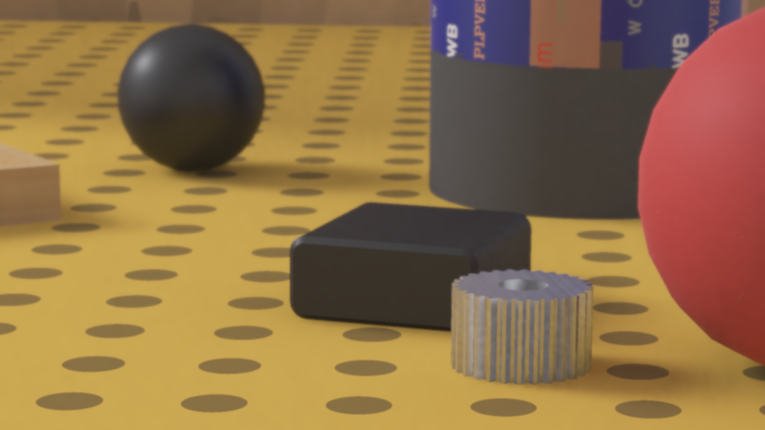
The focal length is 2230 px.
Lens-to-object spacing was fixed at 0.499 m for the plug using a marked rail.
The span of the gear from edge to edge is 0.029 m.
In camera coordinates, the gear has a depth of 0.455 m.
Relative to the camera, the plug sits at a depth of 0.499 m.
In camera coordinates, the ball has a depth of 0.67 m.
